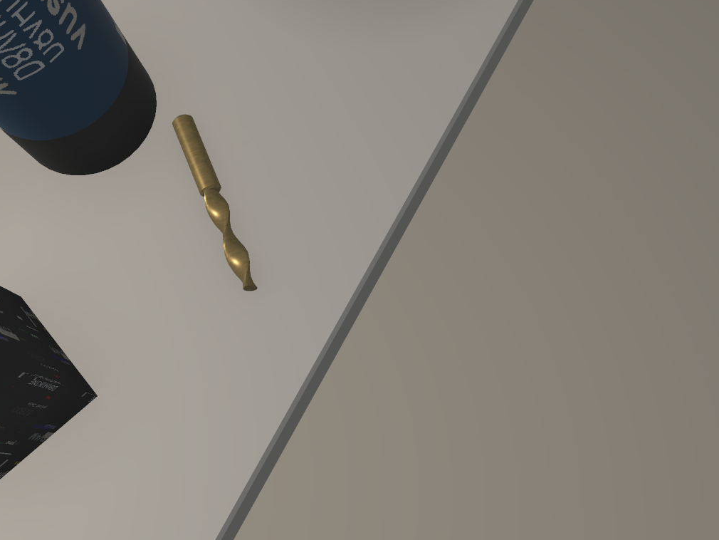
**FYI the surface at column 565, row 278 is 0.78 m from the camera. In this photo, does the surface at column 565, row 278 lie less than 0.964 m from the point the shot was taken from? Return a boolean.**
true

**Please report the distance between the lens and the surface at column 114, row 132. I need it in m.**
0.28

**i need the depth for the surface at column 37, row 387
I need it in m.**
0.231

